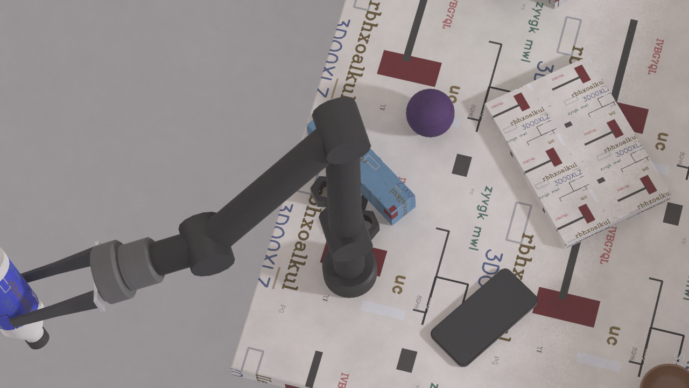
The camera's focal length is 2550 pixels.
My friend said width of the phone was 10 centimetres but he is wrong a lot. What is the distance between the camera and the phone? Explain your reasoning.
True size ≈ 7.0 cm
Opposite edges: (467, 298), (500, 336)
Size in the image = √((500 − 467)² + (336 − 298)²) = 50 px
Depth = focal length × true size / size in the image = 2550 × 7.0 / 50 = 357.0 cm
